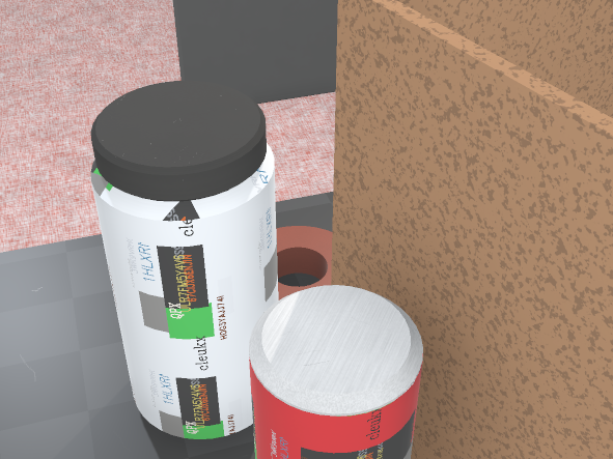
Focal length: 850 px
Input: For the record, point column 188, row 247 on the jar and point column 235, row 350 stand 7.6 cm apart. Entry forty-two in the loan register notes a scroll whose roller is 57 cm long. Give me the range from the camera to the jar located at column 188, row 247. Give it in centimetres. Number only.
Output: 38
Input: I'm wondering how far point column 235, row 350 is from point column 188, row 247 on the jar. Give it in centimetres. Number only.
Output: 7.6
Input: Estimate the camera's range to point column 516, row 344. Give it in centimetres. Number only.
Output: 29.3
